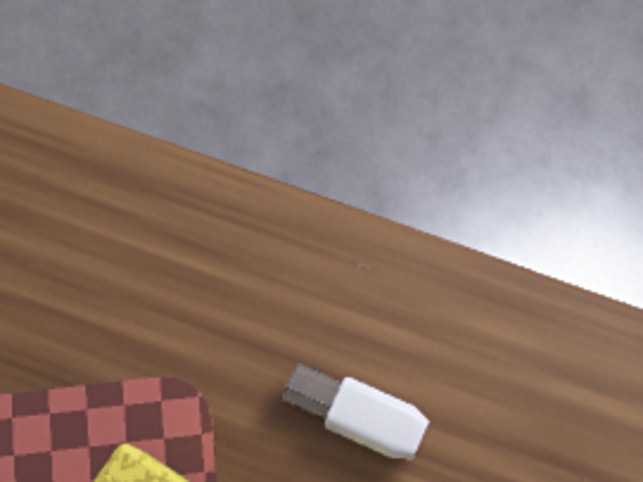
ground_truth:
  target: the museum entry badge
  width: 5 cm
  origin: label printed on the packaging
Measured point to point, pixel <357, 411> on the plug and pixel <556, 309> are 7 cm apart.
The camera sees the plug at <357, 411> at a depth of 33 cm.
